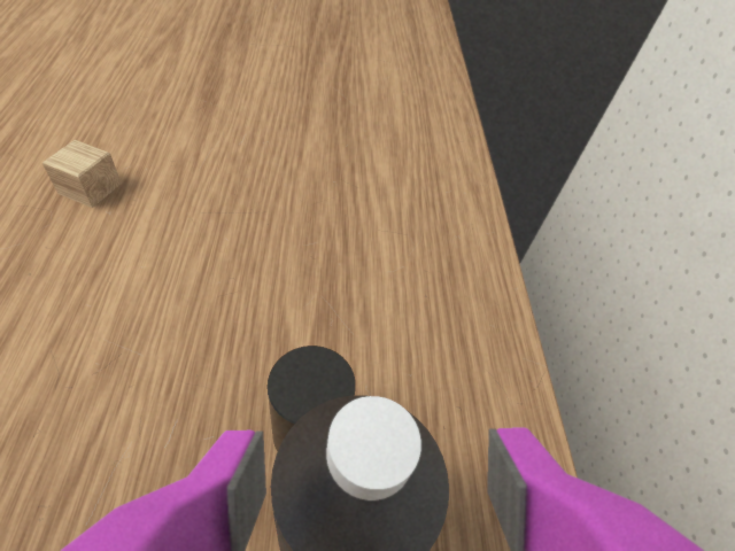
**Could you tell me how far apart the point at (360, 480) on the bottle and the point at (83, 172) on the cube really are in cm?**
33.8 centimetres

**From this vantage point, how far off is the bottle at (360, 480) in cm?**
14.7 centimetres

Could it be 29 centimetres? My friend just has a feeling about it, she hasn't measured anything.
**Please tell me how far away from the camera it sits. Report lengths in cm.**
14.7 centimetres

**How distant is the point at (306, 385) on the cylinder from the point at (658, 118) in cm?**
76.5 centimetres

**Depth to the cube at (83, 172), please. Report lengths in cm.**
36.7 centimetres

